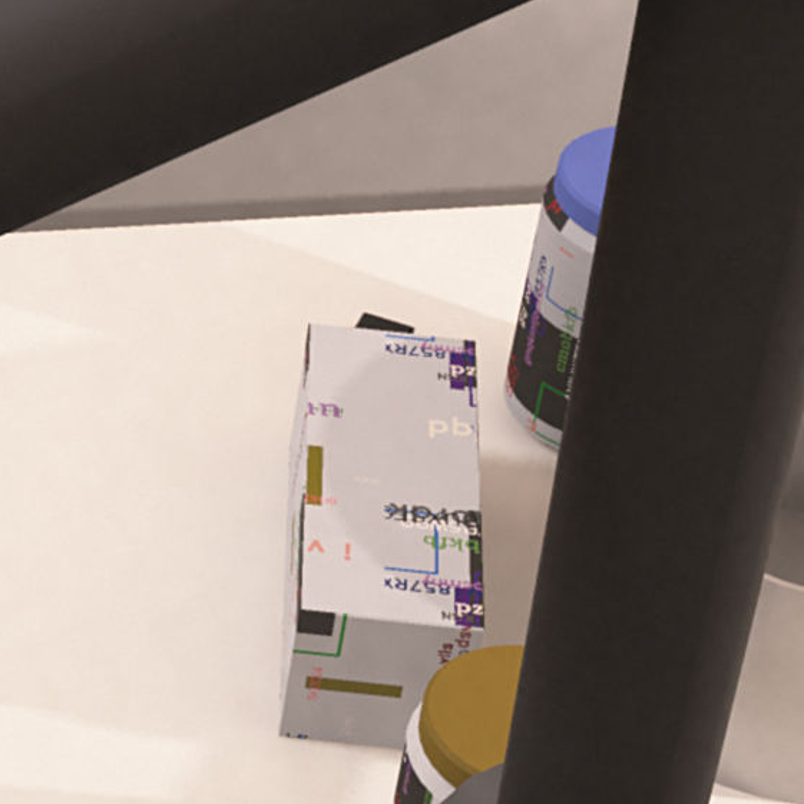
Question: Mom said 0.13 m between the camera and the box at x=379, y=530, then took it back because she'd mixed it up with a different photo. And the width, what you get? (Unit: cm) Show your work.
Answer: Distance: about 136.4 cm
Opposite edges: (287, 533), (481, 541)
Size in pixels = sqrt((481 - 287)^2 + (541 - 533)^2) = 194 px
Focal length: about 3240 px
True size = distance * size in pixels / focal length = 136.4 * 194 / 3240 = 8.2 cm
